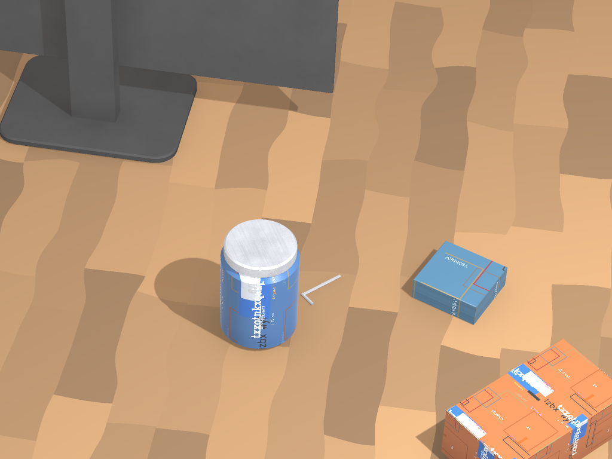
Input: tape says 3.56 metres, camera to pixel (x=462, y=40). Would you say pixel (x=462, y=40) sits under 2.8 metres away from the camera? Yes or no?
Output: No.
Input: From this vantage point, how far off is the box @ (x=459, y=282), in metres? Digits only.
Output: 3.04
